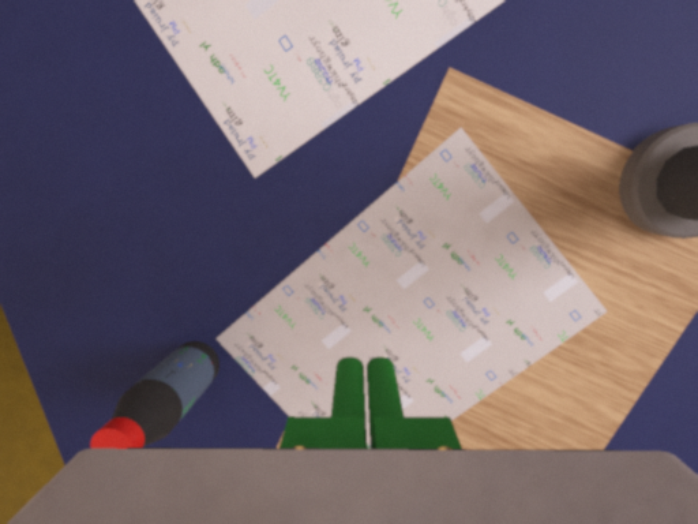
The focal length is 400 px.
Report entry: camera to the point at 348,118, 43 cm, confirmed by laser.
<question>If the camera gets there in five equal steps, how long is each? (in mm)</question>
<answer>86 millimetres.</answer>
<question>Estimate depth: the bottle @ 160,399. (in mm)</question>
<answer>380 millimetres.</answer>
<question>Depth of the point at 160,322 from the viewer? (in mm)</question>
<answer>494 millimetres.</answer>
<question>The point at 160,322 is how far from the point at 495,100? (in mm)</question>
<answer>466 millimetres.</answer>
